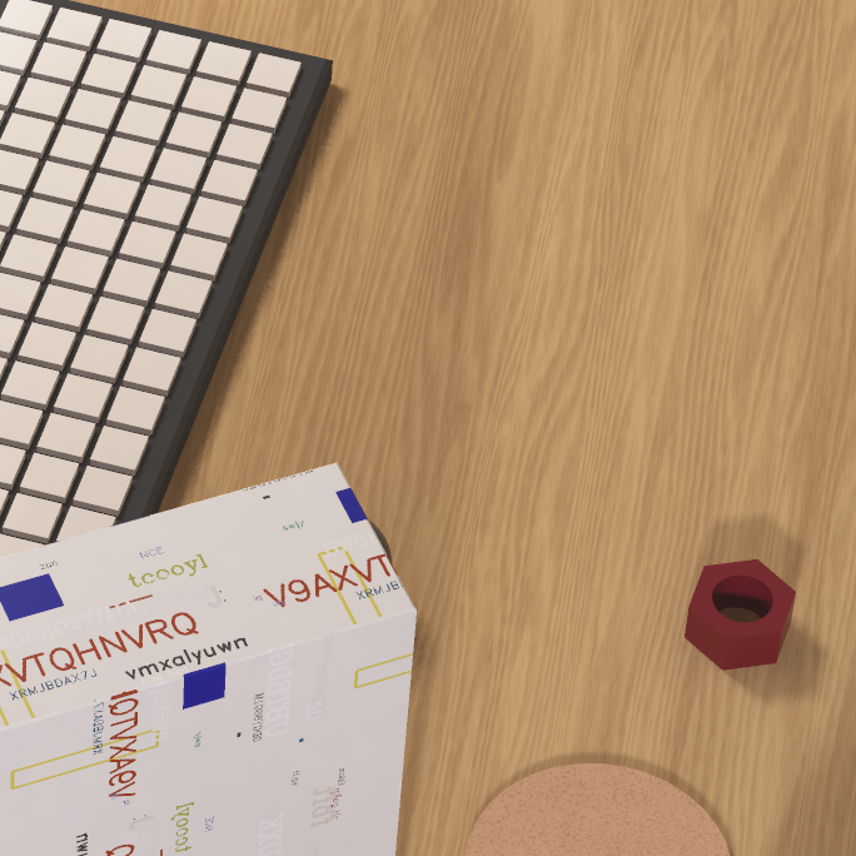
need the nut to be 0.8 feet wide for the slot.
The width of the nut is 0.1 feet.
